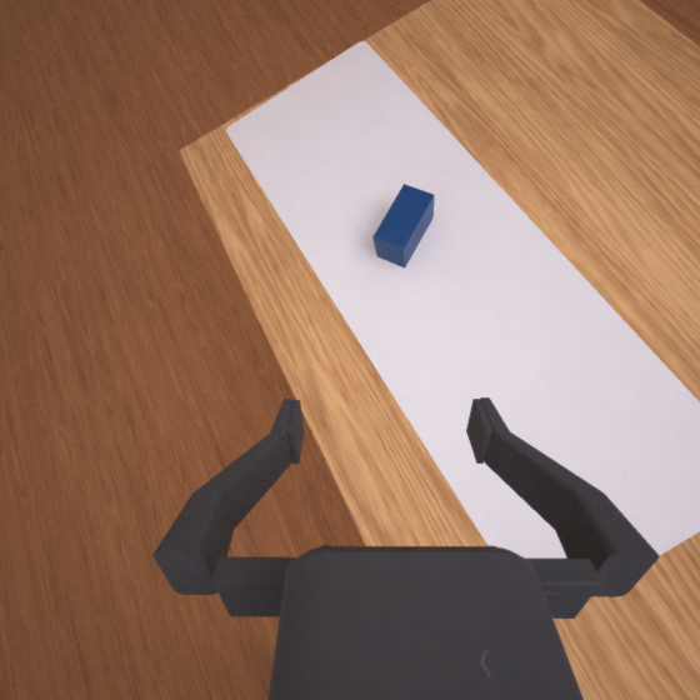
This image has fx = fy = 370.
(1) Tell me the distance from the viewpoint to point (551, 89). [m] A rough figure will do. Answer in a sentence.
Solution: It's 0.42m away.
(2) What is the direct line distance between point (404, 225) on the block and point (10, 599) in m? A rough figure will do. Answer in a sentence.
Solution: I'd say 1.46m.
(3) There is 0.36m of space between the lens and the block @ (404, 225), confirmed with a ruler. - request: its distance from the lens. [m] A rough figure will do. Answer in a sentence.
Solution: The stated value is 0.36m.
